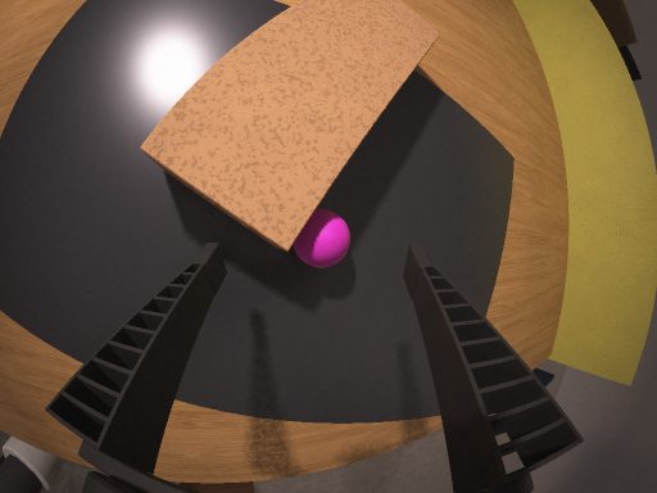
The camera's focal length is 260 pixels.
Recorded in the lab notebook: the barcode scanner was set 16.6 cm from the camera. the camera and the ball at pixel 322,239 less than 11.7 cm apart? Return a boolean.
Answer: false
